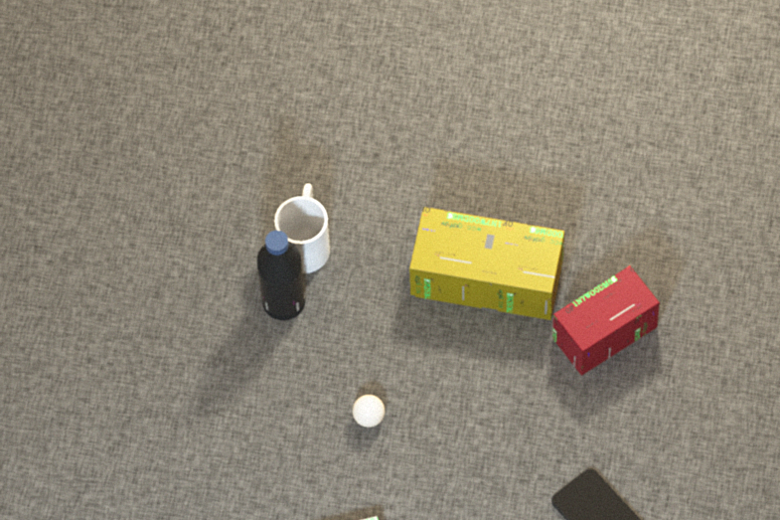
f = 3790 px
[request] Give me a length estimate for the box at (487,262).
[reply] 20 cm.
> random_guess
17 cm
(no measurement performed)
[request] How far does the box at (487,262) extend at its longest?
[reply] 20 cm.
